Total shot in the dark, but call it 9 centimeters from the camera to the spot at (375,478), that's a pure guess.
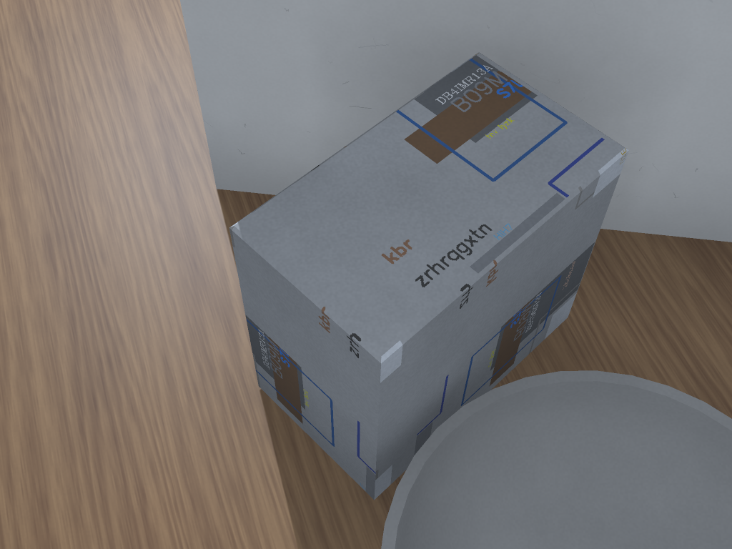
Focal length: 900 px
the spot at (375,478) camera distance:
22 centimeters
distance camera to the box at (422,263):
19 centimeters
